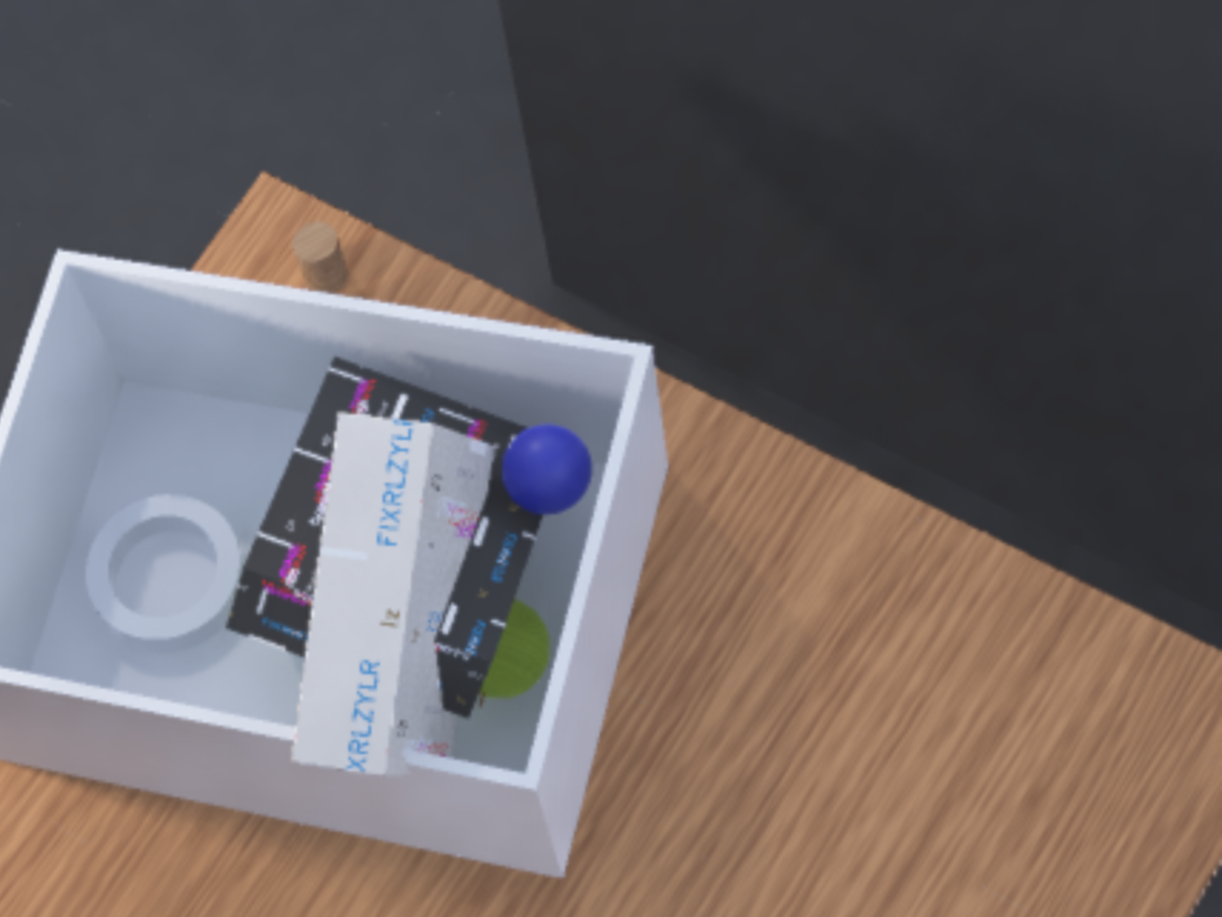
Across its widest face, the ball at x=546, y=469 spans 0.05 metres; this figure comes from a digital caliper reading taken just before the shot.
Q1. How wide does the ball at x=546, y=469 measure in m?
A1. 0.05 metres

